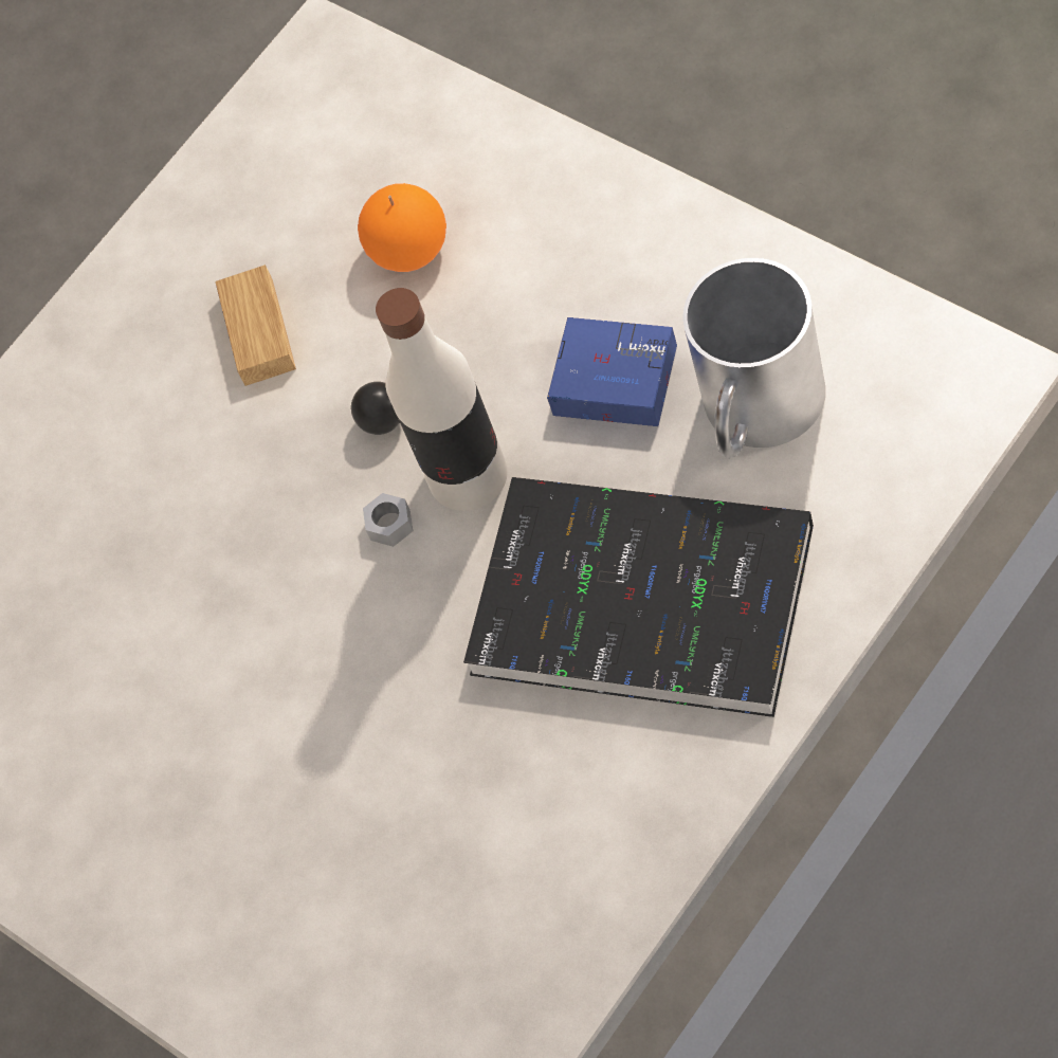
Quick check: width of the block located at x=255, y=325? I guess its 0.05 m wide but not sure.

0.04 m.

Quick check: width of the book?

0.15 m.

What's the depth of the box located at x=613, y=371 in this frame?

2 m.

